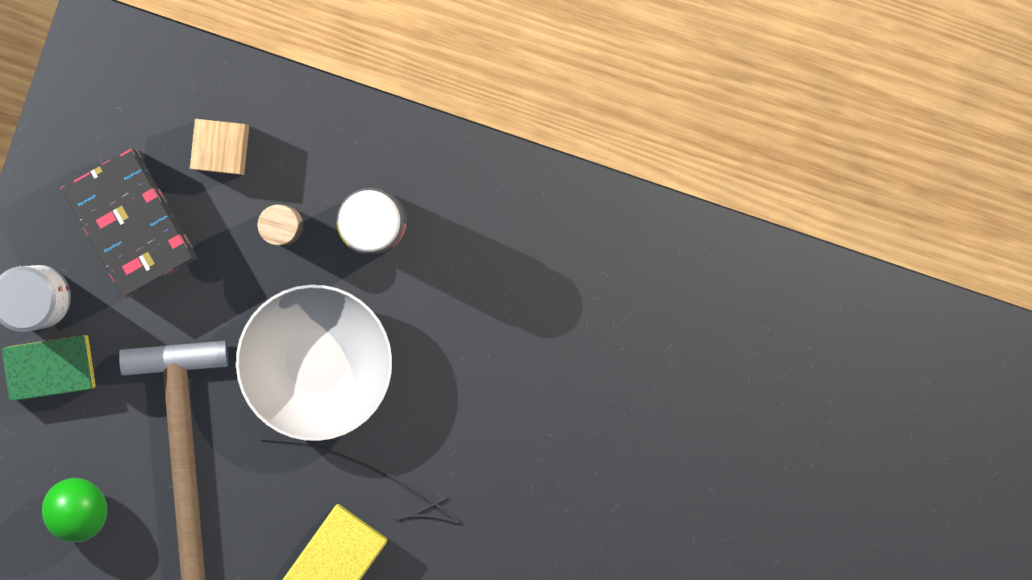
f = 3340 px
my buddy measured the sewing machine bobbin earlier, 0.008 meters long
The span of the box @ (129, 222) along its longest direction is 0.13 meters.
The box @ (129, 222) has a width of 0.09 meters.
